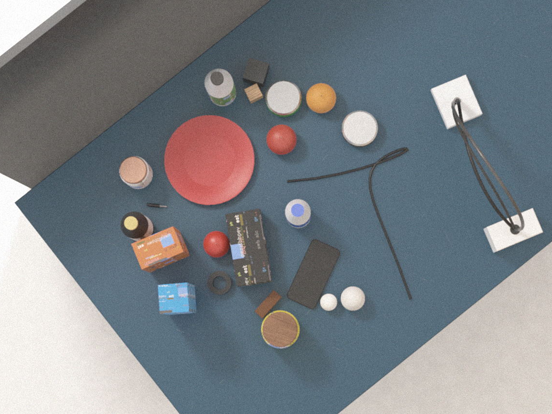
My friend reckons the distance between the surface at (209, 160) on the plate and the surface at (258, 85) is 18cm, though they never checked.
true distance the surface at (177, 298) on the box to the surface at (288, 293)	31cm
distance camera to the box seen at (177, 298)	323cm
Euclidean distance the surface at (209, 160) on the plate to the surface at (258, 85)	21cm
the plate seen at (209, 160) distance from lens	346cm
